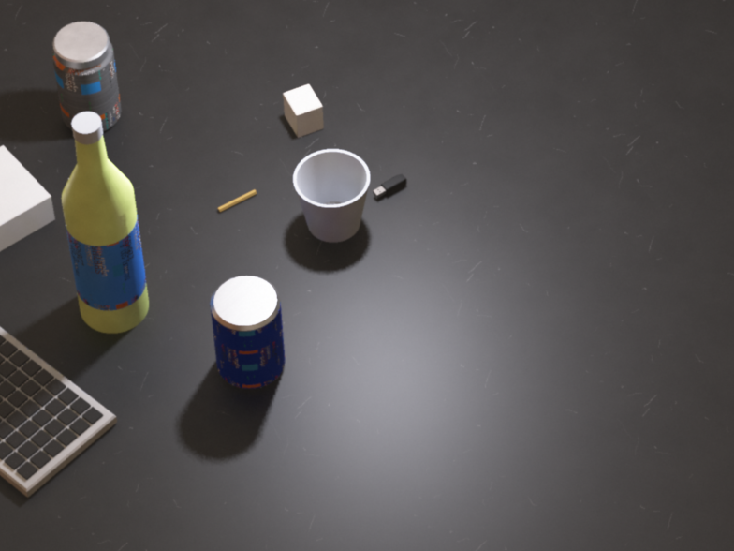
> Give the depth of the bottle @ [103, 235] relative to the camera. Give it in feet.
The depth is 9.7 feet.
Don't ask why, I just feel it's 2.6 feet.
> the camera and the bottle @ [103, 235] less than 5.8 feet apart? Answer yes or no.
no
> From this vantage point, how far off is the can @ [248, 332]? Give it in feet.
It's roughly 9.6 feet from the lens.
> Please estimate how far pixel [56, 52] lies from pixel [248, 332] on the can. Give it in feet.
1.5 feet or so.
